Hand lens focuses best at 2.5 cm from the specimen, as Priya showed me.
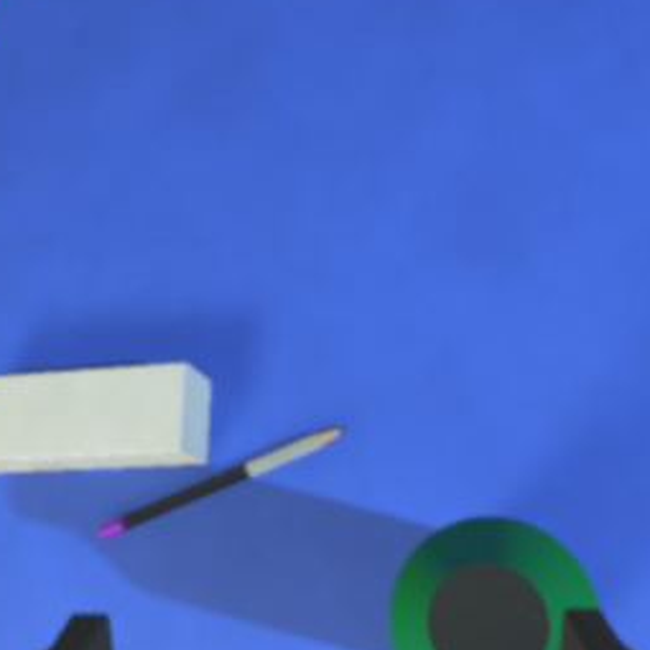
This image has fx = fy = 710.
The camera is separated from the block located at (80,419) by 38 cm.
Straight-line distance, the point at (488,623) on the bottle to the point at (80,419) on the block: 27.6 cm.
